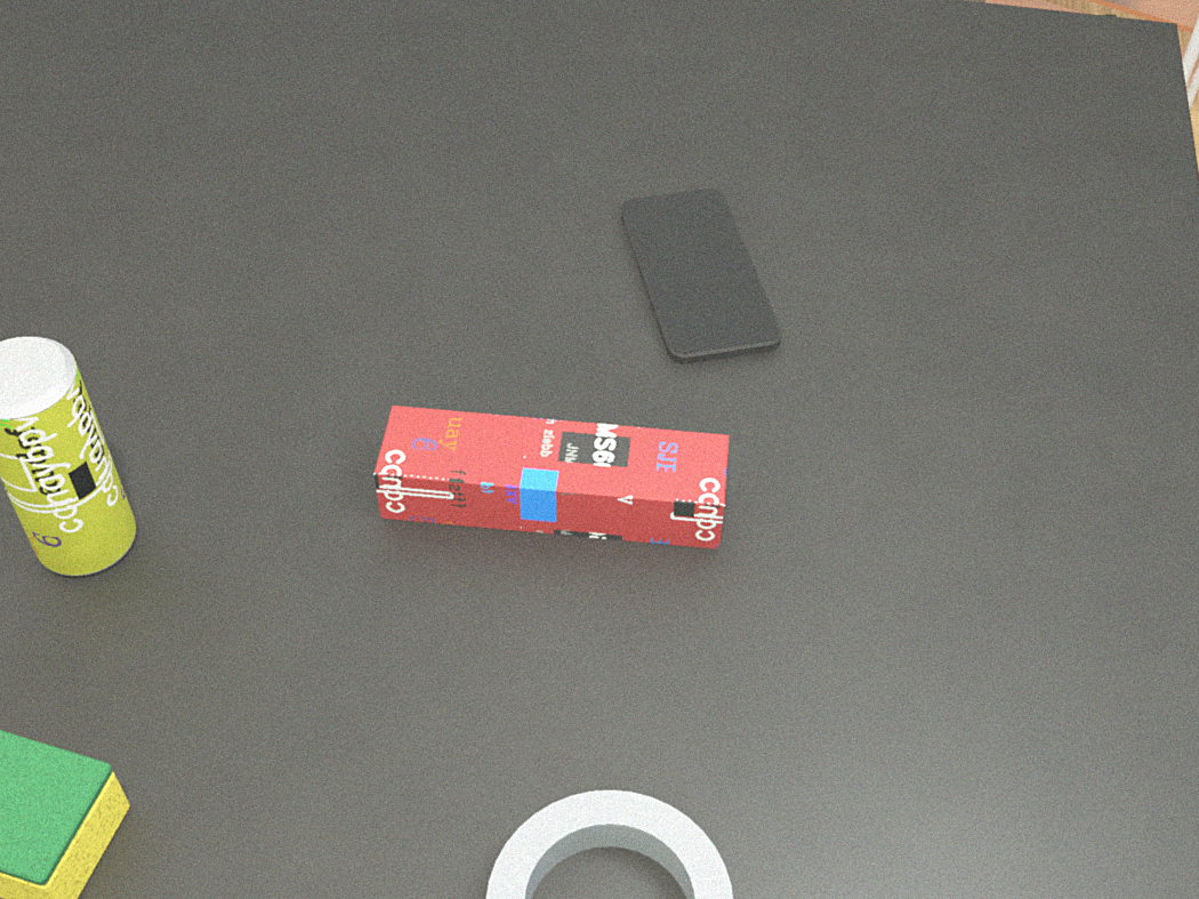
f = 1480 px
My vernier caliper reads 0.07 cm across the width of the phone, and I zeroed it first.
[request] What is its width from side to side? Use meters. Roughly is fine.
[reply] I think there's been a mix-up: it looks like 0.07 metres, not 0.07 cm.
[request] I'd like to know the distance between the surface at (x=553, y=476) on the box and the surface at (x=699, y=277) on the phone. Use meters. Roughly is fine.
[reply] Straight line: 0.21 metres.
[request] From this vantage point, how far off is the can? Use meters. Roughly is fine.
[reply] I'd say 0.71 metres.
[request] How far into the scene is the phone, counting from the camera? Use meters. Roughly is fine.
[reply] Roughly 0.93 metres.
